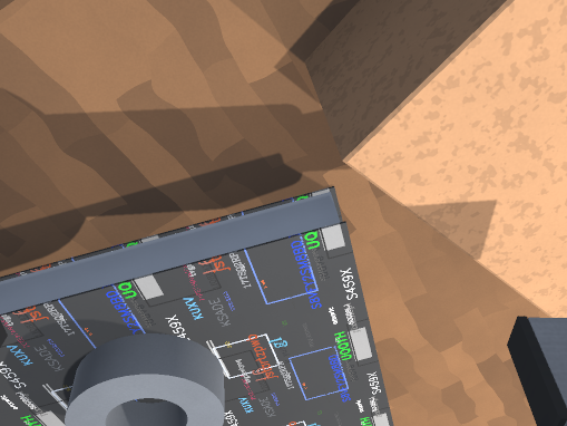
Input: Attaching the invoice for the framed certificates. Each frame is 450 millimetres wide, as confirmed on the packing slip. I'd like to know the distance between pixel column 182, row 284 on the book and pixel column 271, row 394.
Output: They're about 82 millimetres apart.
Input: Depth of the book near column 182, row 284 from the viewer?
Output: 198 millimetres from the camera.
